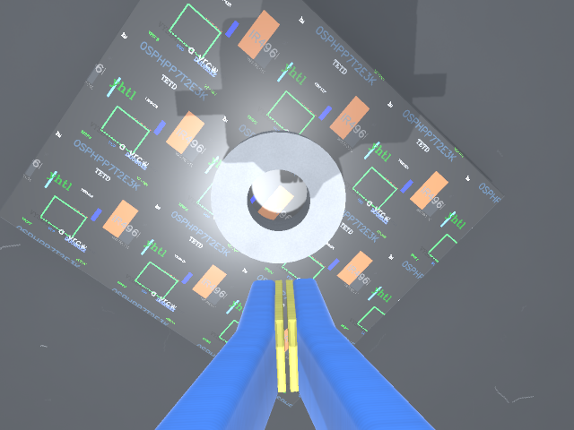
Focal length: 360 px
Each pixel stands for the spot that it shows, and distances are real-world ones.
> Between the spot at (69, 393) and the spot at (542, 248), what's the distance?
Around 34 centimeters
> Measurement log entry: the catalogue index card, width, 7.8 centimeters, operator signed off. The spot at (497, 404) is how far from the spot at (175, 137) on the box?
Around 29.7 centimeters
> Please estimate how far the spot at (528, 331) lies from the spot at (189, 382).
Around 24.4 centimeters
